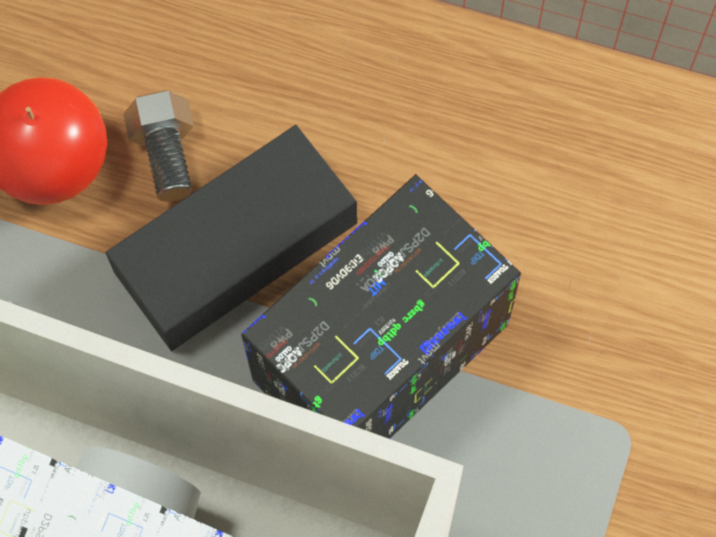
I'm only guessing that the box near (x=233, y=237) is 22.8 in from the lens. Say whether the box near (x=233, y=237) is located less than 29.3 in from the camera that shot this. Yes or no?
no
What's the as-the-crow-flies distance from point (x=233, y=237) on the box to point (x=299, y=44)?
5.4 in
